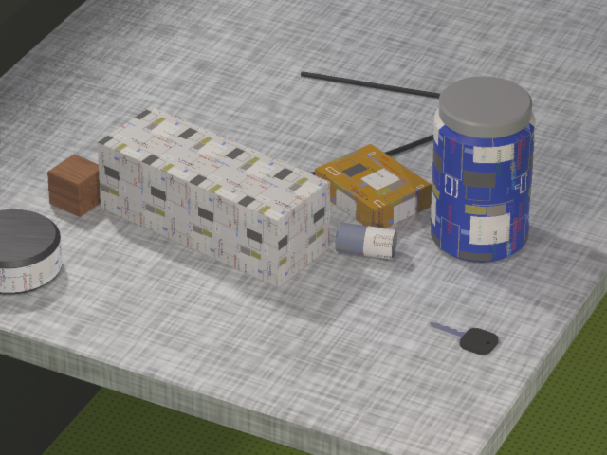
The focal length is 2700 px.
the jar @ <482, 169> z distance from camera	2.28 meters
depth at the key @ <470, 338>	2.24 meters
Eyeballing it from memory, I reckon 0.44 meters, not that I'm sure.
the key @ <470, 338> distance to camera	2.24 meters
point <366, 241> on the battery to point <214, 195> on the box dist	0.14 meters
